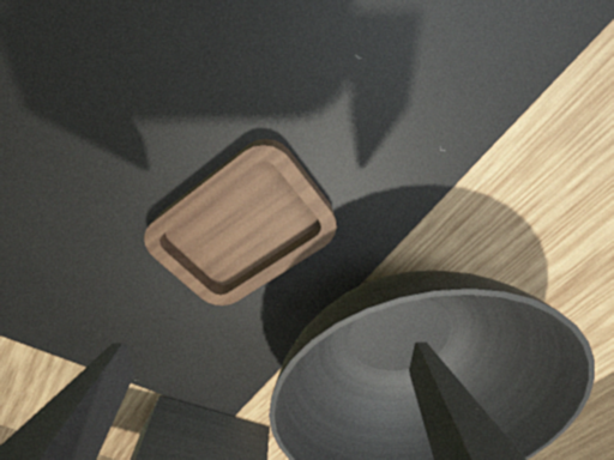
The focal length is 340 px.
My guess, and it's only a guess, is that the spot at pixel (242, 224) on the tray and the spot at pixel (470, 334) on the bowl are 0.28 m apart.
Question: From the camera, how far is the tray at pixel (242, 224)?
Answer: About 0.19 m from the camera.

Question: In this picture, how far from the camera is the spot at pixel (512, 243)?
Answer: Around 0.21 m.

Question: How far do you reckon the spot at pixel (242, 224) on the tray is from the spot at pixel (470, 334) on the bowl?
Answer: ~0.17 m

